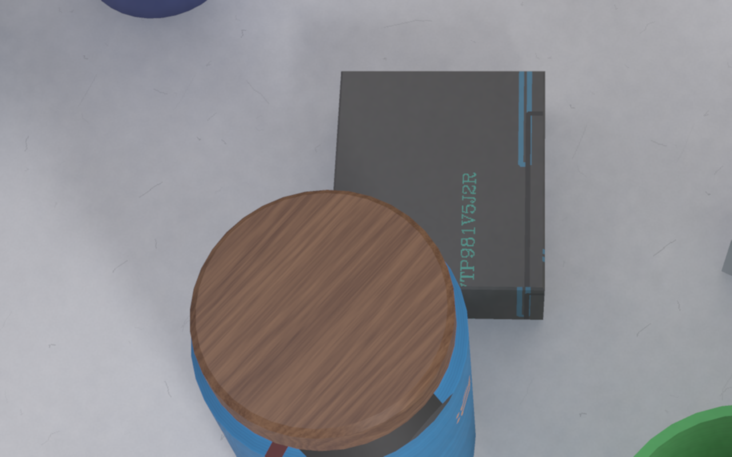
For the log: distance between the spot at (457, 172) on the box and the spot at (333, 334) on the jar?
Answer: 135 mm
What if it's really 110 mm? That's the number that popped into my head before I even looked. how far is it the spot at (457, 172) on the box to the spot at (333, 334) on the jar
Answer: 135 mm
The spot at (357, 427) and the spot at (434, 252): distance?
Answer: 52 mm
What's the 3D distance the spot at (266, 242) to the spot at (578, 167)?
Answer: 173 mm
